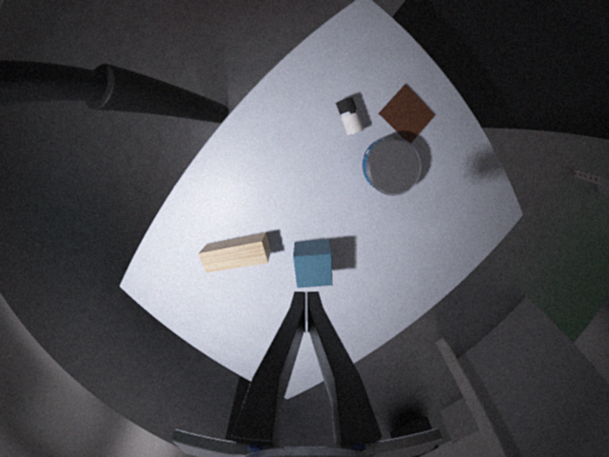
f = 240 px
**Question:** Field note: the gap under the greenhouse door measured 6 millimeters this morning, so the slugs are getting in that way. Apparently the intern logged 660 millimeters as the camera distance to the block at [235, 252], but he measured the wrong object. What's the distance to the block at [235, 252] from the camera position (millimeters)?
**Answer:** 360 mm

